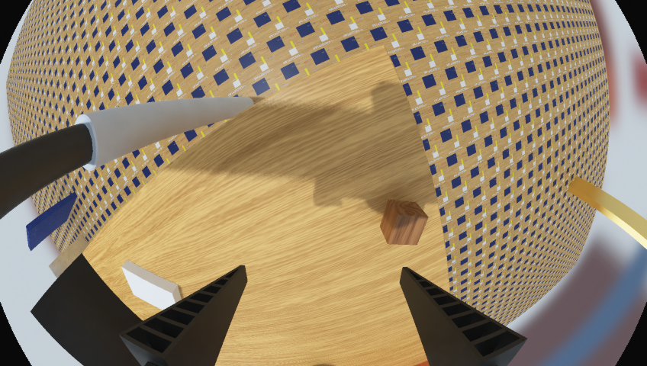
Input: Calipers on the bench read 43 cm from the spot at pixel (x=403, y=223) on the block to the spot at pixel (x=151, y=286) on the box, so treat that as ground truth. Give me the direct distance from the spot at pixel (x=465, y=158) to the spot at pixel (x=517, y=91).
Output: 67.9 cm
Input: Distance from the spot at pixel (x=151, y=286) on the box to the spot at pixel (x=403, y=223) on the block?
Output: 43 cm
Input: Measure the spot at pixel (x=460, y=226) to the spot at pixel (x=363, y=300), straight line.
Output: 136.7 cm
